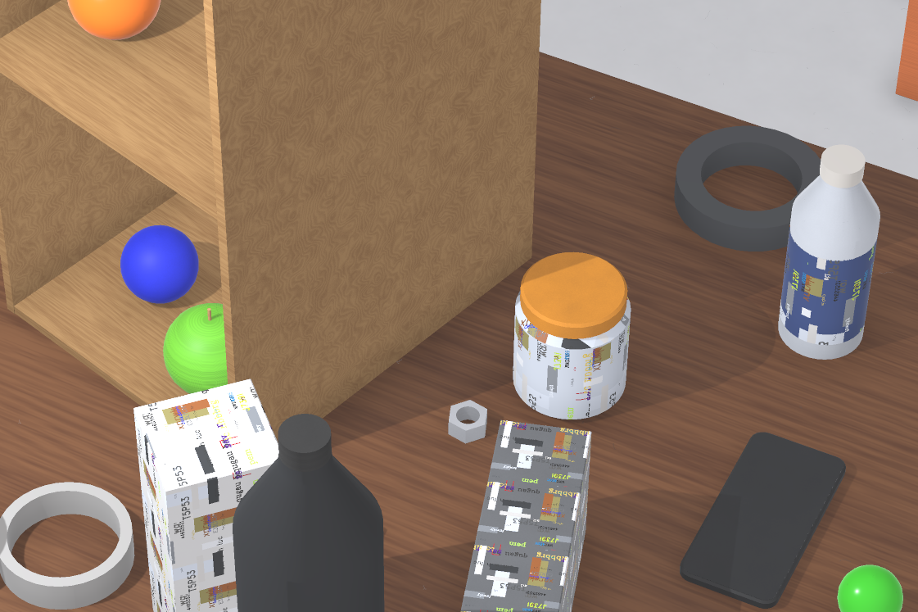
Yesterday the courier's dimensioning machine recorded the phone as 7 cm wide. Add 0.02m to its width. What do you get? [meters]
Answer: 0.09m
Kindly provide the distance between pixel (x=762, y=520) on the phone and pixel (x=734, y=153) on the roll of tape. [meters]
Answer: about 0.36m
